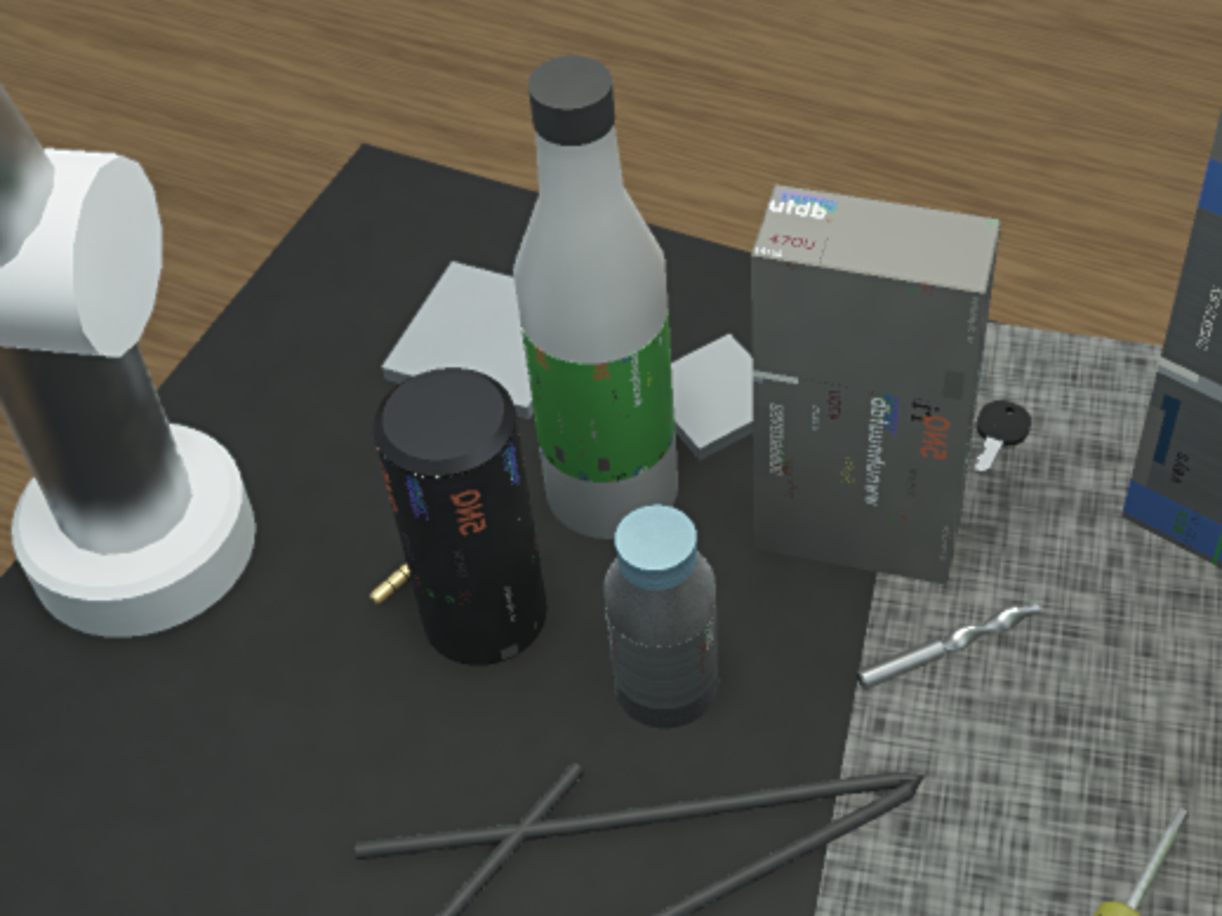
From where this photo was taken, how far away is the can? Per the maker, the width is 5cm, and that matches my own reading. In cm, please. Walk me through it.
True span = 5.0 cm, as given
Edges: (398, 529), (529, 503)
Span in pixels = sqrt((529 - 398)^2 + (529 - 503)^2) = 134 px
Focal length: about 1800 px
Depth = focal length * true span / span in pixels = 1800 * 5.0 / 134 = 67.2 cm
